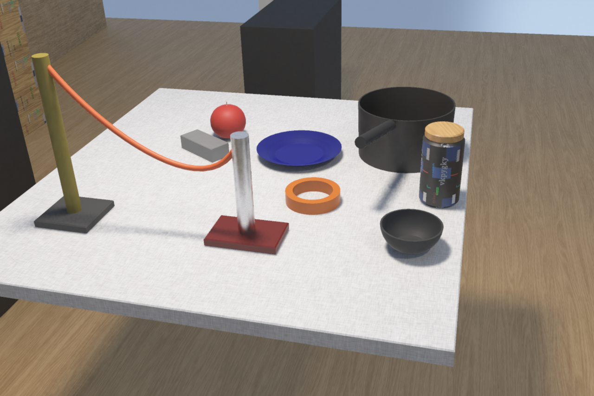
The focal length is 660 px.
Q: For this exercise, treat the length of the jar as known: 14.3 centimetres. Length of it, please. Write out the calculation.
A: Physical span = 14.3 cm (given)
So the length is 14.3 cm.
